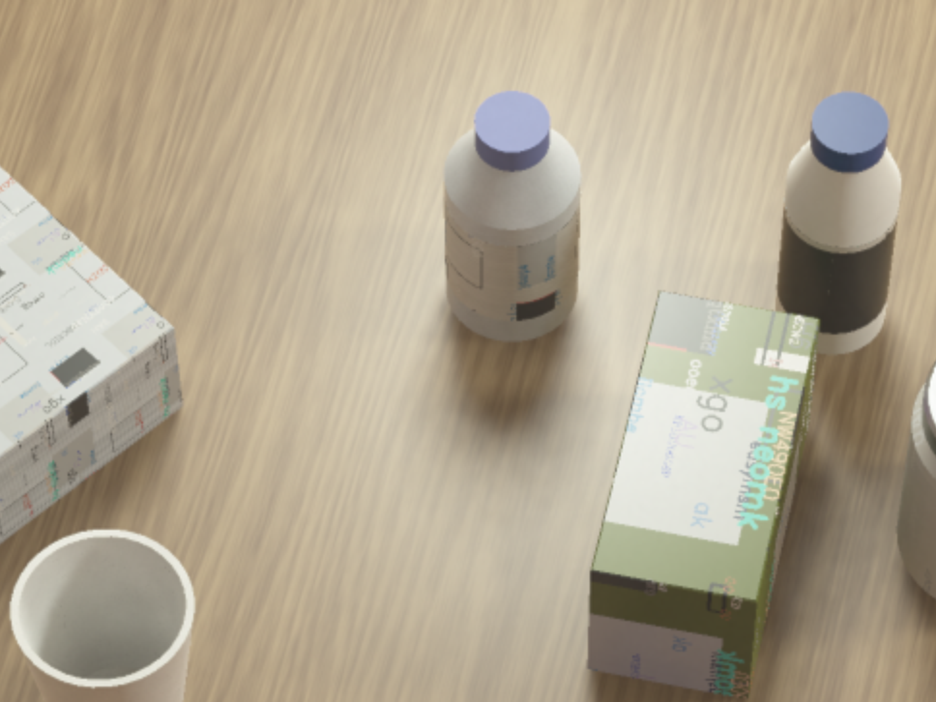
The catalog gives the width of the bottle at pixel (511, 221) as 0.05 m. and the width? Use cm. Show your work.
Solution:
Real span = 5.0 cm (your figure)
There's nothing to calculate: the width is 5.0 cm.
